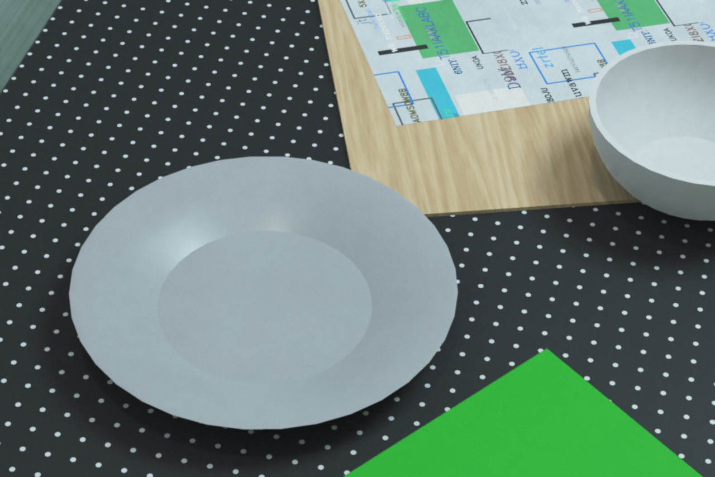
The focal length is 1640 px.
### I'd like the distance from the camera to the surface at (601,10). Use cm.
85.5 cm.

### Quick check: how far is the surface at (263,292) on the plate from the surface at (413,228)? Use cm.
7.1 cm.

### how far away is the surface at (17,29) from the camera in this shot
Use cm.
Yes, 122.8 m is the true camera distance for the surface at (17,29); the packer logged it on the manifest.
It looks closer to 122.8 cm, so I'd double-check that 122.8 m.

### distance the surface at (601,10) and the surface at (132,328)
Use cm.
32.8 cm.

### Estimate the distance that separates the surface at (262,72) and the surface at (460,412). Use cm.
25.4 cm.

